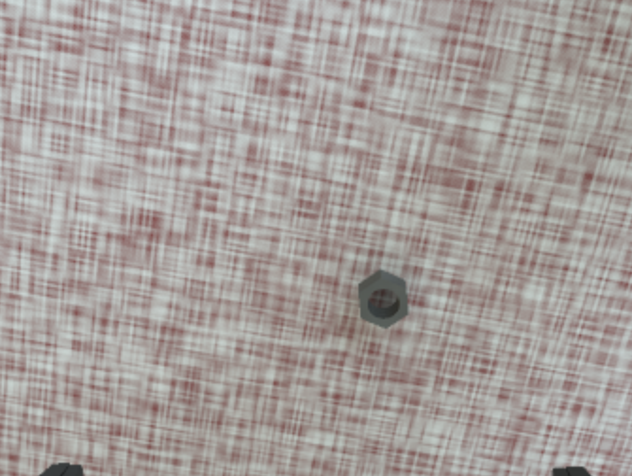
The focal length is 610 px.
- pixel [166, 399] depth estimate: 183 millimeters
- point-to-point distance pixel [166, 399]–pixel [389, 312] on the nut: 71 millimeters
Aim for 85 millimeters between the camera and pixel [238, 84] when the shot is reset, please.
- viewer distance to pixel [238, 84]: 154 millimeters
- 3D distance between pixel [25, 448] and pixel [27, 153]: 90 millimeters
